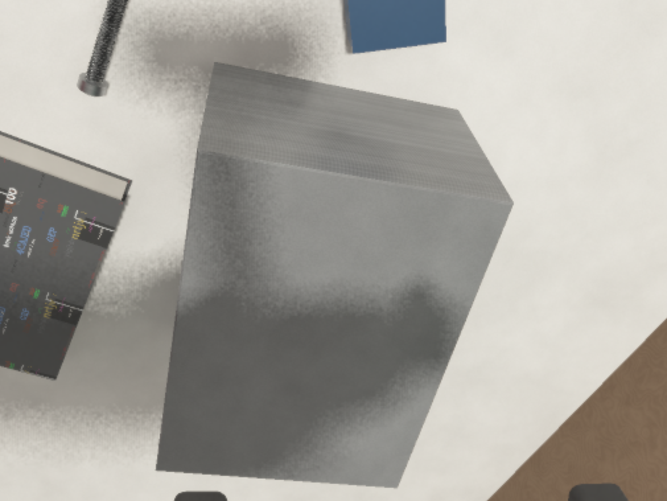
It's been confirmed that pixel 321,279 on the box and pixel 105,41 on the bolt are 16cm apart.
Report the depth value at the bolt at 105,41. 34.3cm.
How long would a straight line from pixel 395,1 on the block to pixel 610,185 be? 18.8cm.
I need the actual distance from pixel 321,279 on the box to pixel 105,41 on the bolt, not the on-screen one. 16cm.
